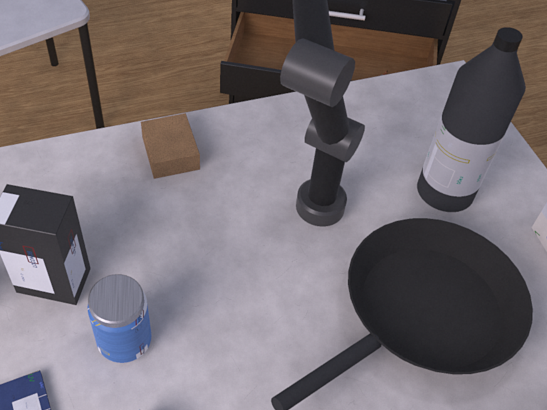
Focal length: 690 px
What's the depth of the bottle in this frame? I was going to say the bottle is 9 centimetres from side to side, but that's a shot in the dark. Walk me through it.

True size ≈ 8.6 cm
Endpoints: (445, 104), (505, 132)
Apparent size = sqrt((505 - 445)^2 + (132 - 104)^2) = 66 px
Depth = focal length * true size / apparent size = 690 * 8.6 / 66 = 89.9 cm
